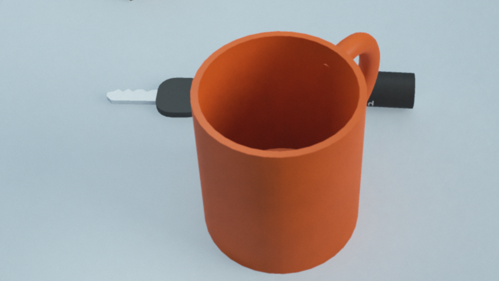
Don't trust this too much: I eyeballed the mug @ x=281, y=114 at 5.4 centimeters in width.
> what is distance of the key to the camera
44.5 centimeters
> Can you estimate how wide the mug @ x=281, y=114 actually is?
6.7 centimeters
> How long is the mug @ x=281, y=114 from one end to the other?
10.3 centimeters
